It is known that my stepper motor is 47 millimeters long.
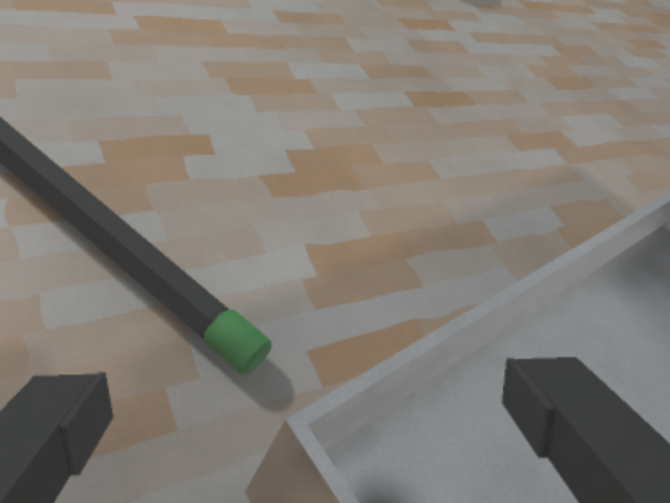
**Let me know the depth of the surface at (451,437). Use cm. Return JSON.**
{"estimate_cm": 12}

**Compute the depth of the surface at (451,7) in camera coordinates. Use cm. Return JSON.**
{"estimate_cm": 30.2}

